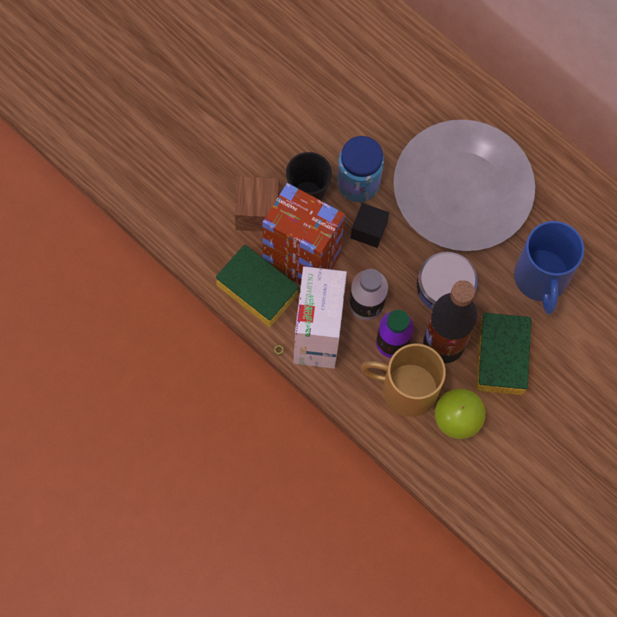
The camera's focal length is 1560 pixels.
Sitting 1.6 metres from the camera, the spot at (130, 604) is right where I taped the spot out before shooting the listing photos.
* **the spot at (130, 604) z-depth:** 1.6 metres
